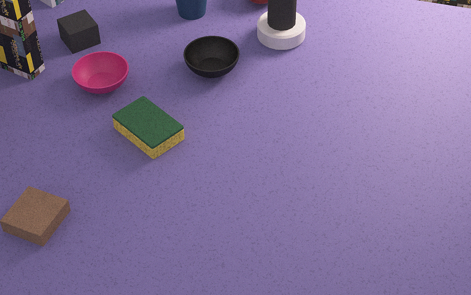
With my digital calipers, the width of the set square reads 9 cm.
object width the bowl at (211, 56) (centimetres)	10
